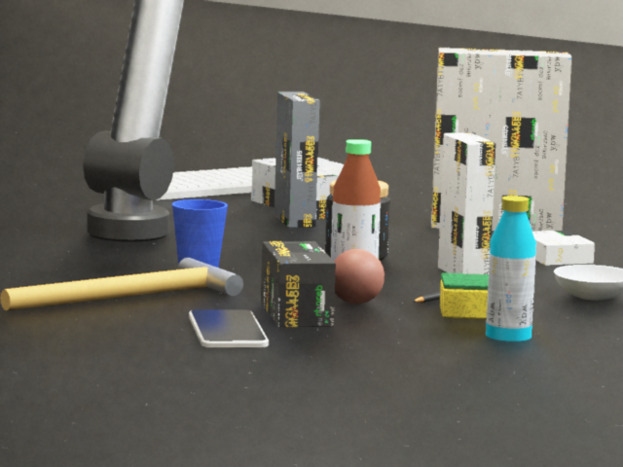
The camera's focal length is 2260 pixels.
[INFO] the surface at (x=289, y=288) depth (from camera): 2.61 m
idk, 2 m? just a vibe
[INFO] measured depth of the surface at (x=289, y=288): 2.61 m
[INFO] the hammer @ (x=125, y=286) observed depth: 2.73 m
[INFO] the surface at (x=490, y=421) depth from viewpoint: 2.25 m
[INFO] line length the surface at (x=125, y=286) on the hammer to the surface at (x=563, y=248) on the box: 0.63 m
